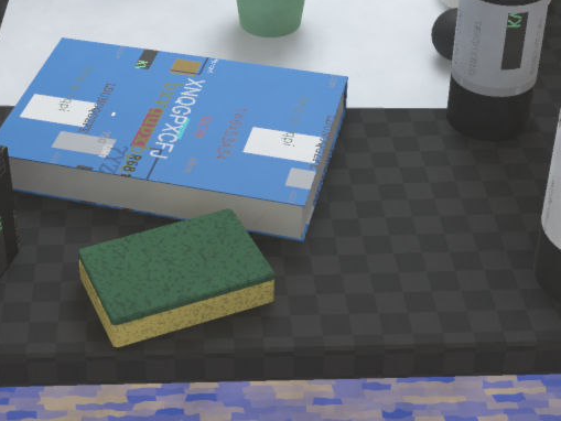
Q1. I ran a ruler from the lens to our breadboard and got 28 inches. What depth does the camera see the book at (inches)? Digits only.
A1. 35.6

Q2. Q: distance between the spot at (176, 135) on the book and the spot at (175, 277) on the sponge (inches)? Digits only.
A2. 5.5

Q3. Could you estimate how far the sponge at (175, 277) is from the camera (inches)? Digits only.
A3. 31.2

